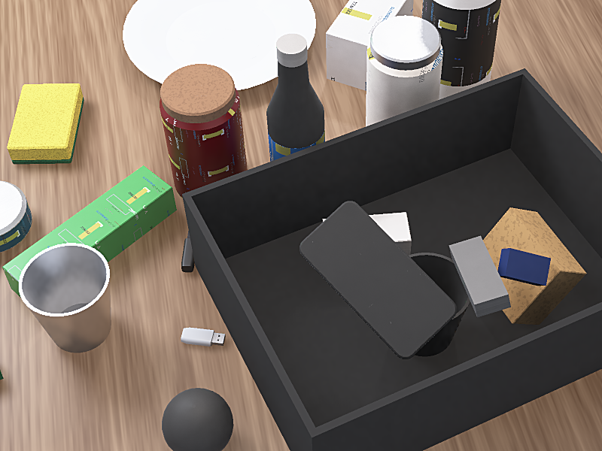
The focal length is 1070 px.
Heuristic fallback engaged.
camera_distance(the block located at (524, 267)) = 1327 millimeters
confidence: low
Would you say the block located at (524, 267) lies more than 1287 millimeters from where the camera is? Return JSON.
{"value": false}
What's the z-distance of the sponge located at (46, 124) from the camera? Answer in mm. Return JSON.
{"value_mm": 1259}
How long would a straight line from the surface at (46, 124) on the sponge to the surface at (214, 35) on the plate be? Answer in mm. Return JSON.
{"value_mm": 261}
